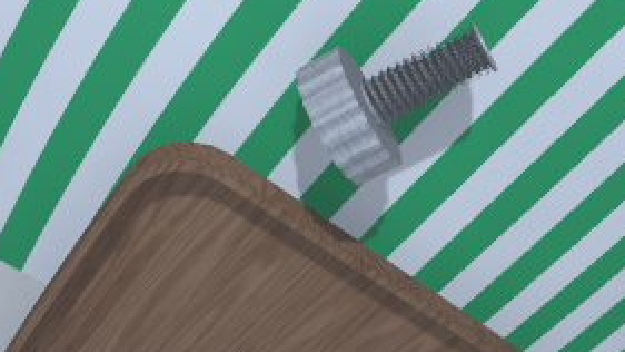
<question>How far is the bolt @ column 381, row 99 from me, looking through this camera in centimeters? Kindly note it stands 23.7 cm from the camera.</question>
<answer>23.7 cm</answer>
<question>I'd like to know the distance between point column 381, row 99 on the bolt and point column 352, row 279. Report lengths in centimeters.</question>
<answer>10.8 cm</answer>
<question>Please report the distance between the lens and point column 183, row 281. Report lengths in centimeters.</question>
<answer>31.4 cm</answer>
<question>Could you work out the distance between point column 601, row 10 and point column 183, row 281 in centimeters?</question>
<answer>21.8 cm</answer>
